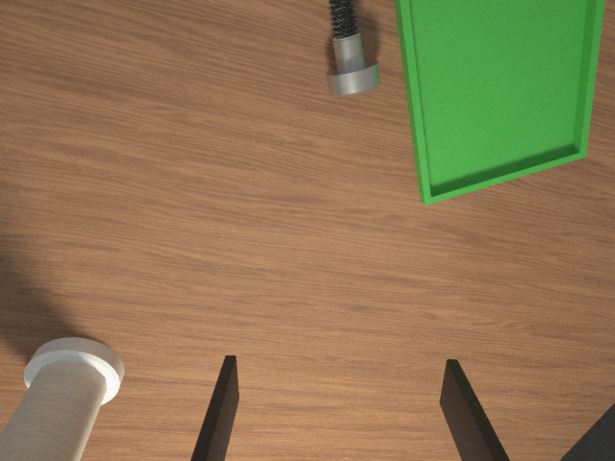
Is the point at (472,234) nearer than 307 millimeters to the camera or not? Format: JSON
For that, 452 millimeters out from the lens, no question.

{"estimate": false}

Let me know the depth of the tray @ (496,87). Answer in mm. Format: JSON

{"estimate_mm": 364}

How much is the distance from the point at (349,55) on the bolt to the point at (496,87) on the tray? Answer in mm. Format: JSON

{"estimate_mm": 159}

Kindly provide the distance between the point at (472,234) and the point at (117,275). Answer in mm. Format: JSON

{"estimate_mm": 411}

